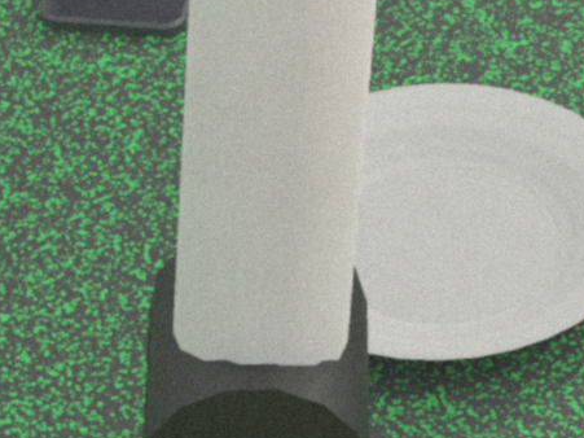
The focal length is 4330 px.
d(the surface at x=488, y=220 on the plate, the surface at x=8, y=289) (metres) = 0.21
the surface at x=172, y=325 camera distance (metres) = 1.69
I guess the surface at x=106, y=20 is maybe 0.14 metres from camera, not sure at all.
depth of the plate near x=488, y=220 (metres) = 1.9
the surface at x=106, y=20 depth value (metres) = 2.02
